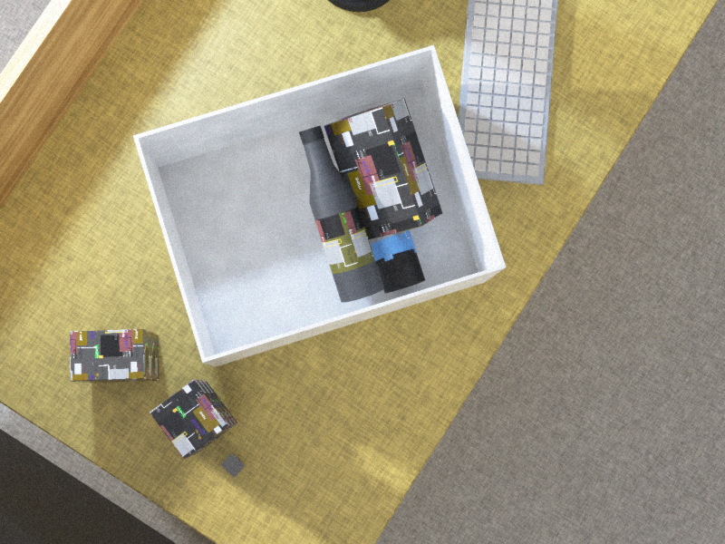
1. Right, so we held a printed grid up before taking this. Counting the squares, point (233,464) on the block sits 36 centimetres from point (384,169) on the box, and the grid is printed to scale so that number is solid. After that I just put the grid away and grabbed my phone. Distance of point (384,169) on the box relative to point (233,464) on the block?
According to the information above, 36 centimetres.
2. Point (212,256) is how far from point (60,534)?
I get 45 centimetres.
